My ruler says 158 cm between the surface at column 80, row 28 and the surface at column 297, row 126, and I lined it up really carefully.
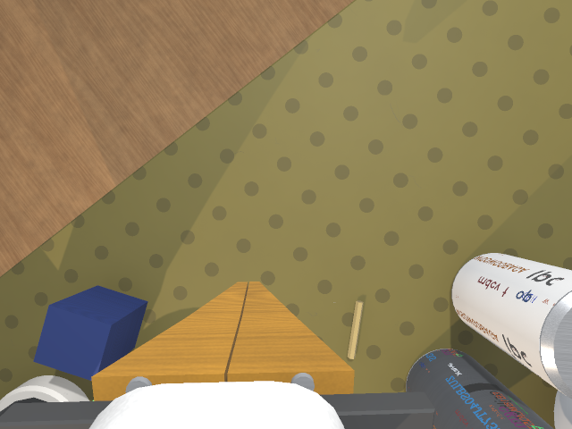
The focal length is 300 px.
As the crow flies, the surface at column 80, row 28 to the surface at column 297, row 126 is 158 cm.
